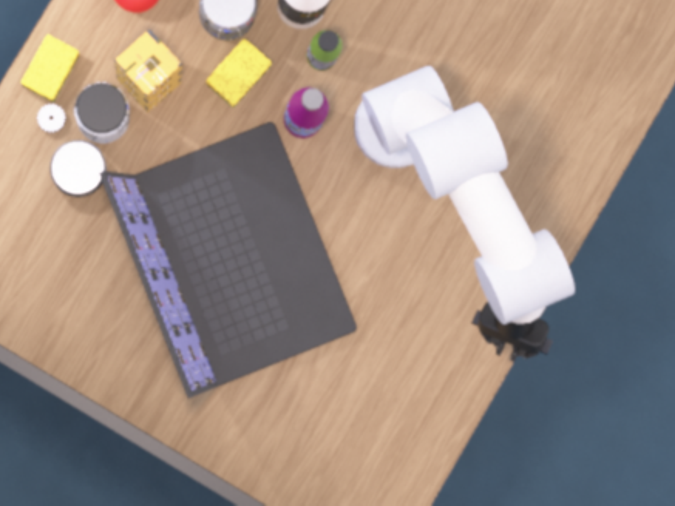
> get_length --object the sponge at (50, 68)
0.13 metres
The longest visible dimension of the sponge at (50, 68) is 0.13 metres.
